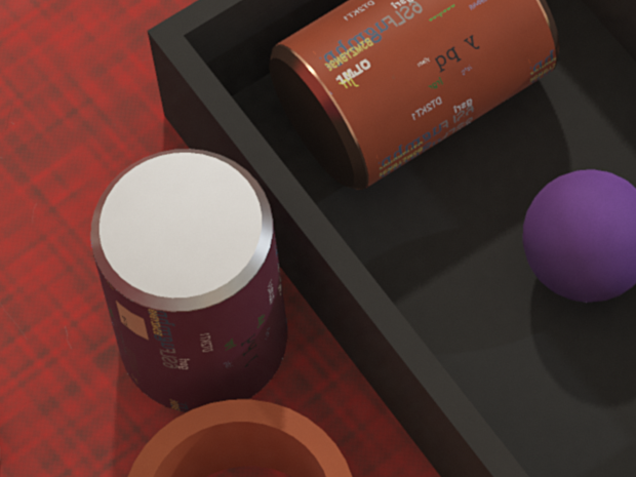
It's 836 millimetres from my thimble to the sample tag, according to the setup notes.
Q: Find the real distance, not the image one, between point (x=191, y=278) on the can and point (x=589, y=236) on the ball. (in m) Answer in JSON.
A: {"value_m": 0.175}
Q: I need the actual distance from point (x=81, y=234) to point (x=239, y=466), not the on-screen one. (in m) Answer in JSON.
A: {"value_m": 0.135}
